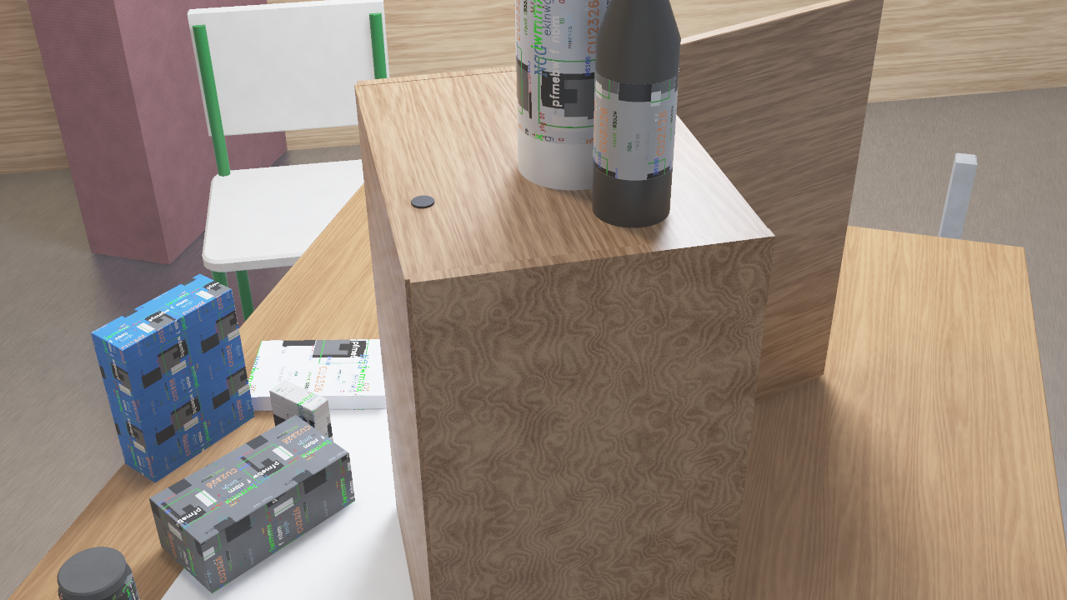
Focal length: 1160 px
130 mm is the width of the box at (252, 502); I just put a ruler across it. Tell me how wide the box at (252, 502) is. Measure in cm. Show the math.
Actual size = 13.0 cm (given)
No estimate is needed, so the answer is 13.0 cm.
